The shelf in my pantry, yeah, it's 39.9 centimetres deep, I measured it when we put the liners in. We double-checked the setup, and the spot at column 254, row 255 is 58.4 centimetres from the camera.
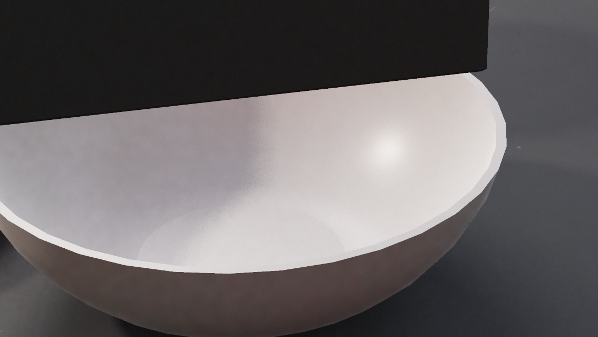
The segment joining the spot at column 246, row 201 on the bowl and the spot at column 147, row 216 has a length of 3.3 centimetres.
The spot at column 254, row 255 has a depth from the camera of 58.4 centimetres.
